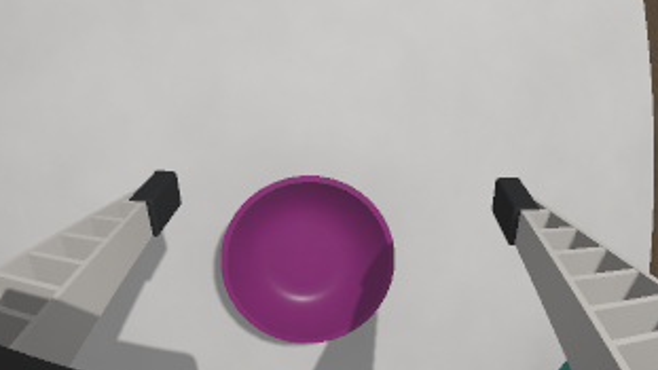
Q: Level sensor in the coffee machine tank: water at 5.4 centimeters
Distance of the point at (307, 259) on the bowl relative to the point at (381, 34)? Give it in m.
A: Roughly 0.125 metres in a straight line.
